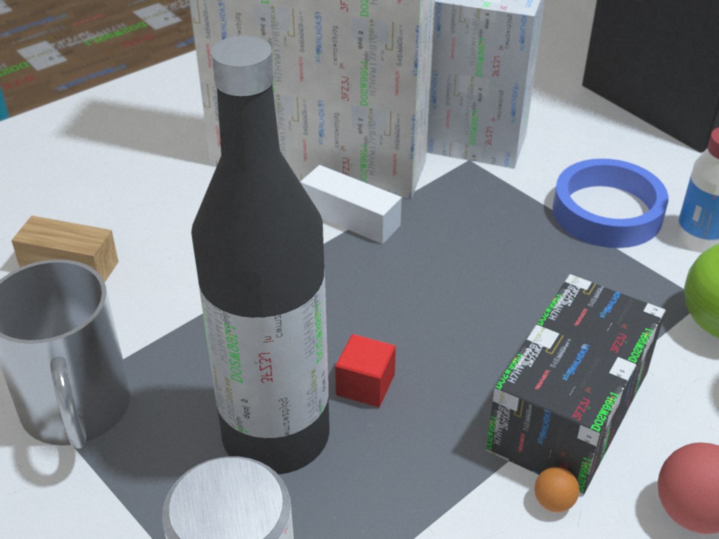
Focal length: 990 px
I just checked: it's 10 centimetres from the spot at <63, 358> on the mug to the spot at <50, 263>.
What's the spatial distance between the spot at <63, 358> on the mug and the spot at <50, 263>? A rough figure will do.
10 centimetres.
